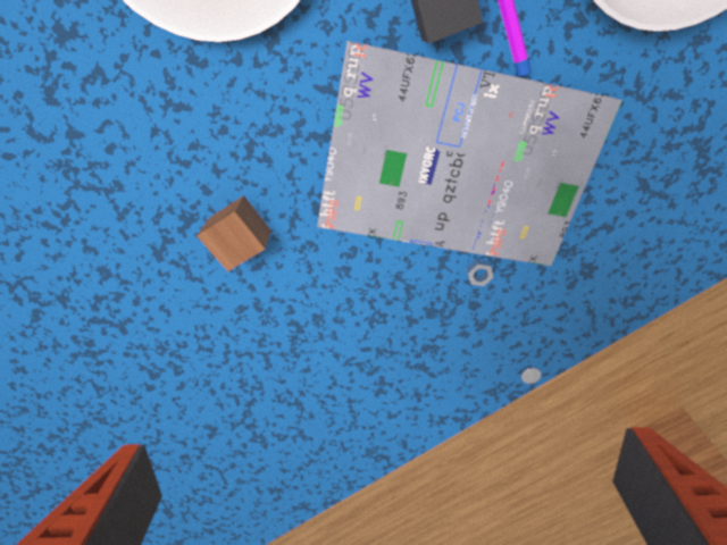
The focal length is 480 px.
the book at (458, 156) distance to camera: 36 centimeters
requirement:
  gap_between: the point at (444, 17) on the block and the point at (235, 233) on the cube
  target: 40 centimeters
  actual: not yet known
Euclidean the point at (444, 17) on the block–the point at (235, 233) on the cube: 20 centimeters
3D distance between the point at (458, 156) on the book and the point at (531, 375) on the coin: 24 centimeters
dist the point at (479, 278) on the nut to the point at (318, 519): 174 centimeters
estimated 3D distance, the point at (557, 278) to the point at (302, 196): 23 centimeters
